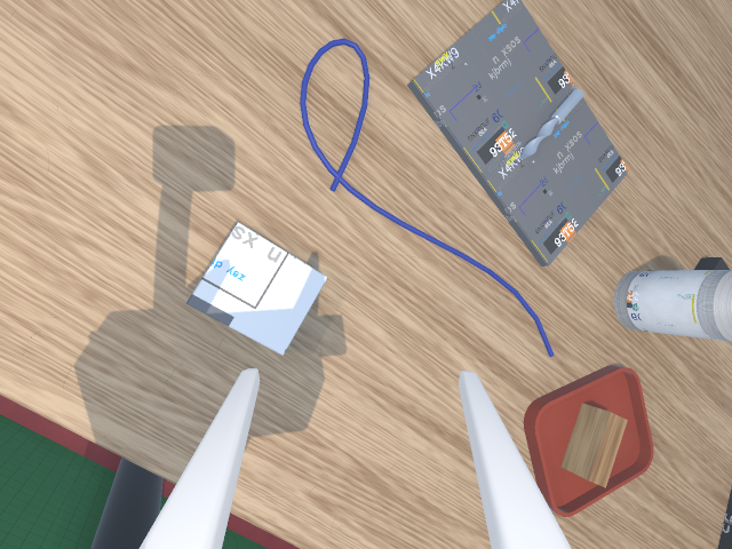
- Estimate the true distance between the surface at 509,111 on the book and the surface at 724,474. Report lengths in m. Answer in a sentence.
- The 3D distance between the surface at 509,111 on the book and the surface at 724,474 comes to 0.492 meters.
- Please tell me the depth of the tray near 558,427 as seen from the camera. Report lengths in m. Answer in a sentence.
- Along the camera's viewing axis, the tray near 558,427 is 0.452 meters out.
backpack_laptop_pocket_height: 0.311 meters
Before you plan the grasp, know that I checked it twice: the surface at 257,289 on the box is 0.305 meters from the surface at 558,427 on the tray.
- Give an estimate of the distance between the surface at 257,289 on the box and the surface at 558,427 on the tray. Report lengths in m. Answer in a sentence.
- Going straight from the surface at 257,289 on the box to the surface at 558,427 on the tray covers 0.305 meters.
